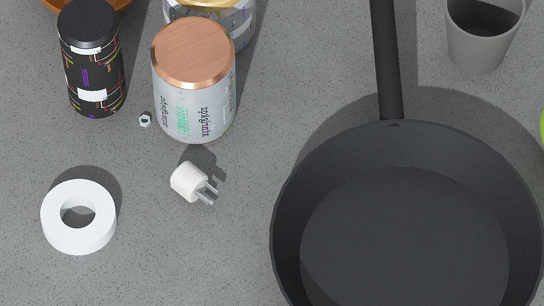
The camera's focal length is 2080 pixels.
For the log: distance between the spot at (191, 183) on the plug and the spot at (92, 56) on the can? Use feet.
0.5ft

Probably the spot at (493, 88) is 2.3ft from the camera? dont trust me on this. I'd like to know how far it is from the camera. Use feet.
6.3ft

